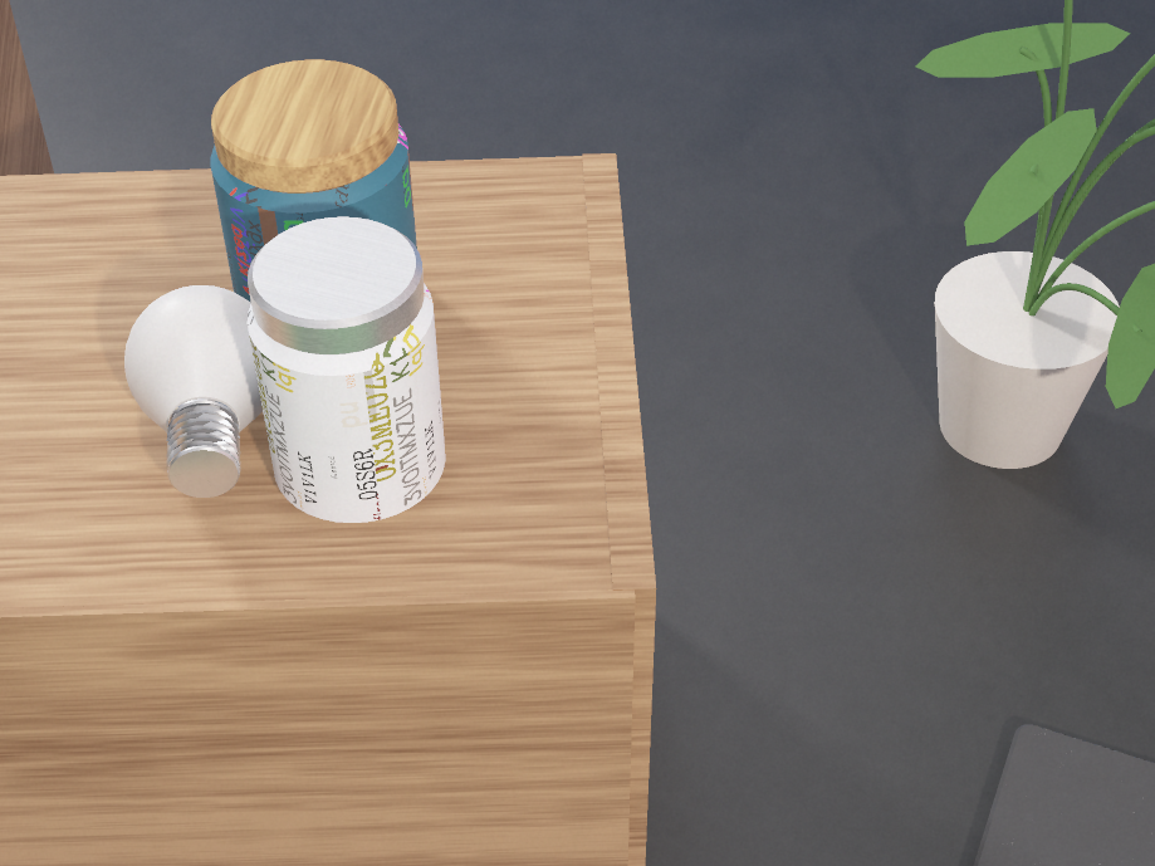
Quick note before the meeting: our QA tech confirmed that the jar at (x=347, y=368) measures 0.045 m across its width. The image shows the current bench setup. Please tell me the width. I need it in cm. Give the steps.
True span ≈ 4.5 cm, as given
No estimate is needed, so the answer is 4.5 cm.
